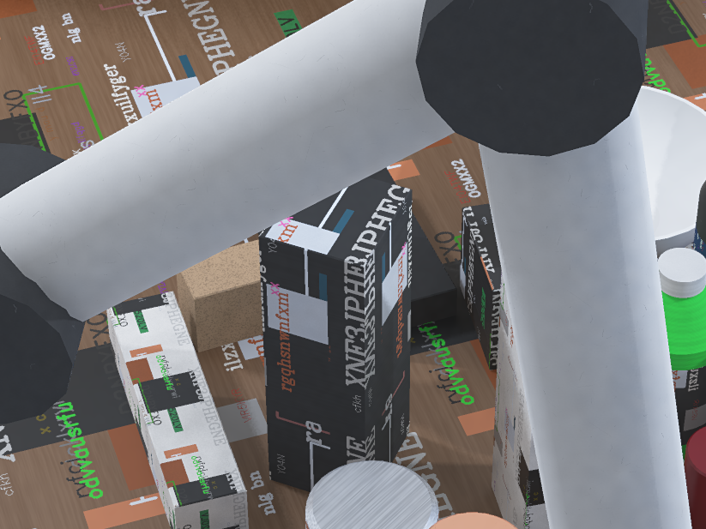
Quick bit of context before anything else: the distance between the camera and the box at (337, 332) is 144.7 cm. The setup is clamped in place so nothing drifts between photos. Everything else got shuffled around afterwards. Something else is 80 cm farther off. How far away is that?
224.7 cm.

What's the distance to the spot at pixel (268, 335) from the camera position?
Around 147.4 cm.

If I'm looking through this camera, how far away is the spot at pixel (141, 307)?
Around 161.6 cm.

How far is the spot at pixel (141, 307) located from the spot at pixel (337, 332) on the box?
Around 21.2 cm.

